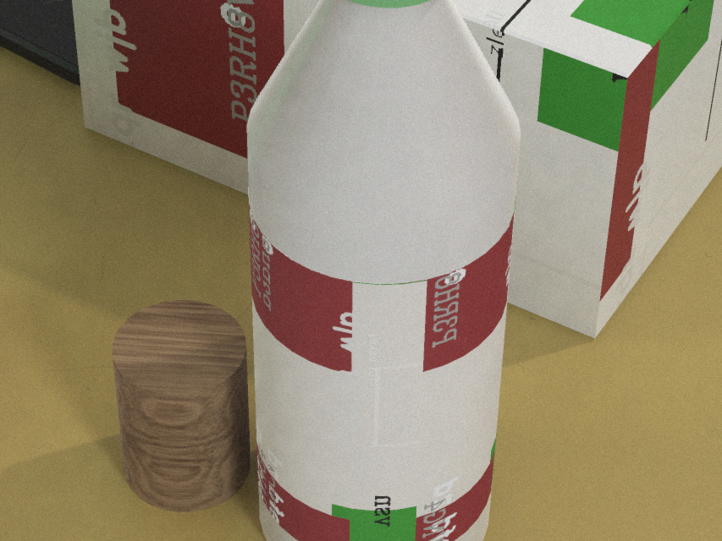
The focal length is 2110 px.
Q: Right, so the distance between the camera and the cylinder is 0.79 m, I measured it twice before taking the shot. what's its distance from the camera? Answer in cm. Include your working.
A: Depth = 79.0 cm, as given
There's nothing to calculate: the depth is 79.0 cm.
